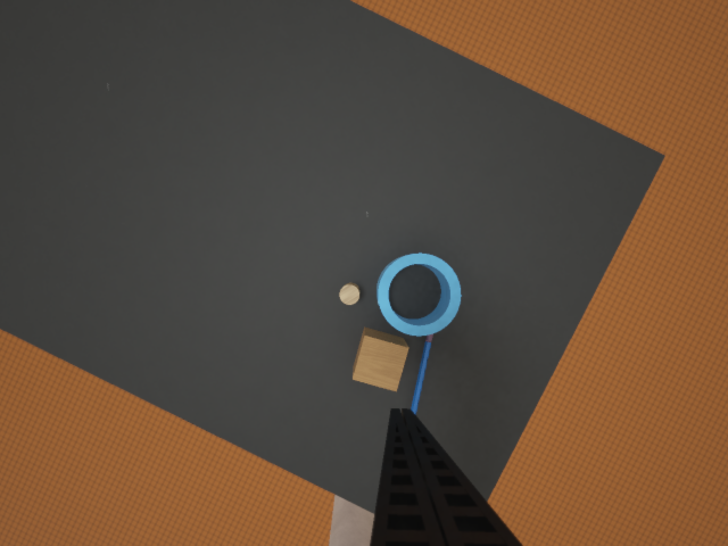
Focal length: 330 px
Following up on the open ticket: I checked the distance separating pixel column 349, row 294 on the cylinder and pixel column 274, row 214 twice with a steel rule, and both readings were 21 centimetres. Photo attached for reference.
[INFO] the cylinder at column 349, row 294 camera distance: 54.4 centimetres
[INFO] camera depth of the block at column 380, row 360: 53.6 centimetres
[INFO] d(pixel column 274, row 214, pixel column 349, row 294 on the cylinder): 21 centimetres
